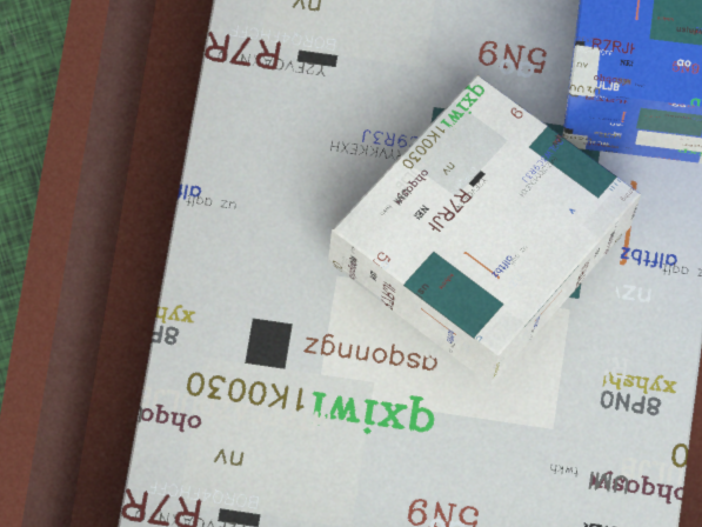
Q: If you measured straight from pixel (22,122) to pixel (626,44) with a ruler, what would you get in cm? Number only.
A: 26.2
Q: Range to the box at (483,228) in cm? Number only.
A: 108.6
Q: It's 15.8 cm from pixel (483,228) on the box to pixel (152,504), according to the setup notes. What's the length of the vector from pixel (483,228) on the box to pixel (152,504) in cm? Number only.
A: 15.8
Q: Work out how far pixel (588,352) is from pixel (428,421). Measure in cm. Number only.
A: 6.5
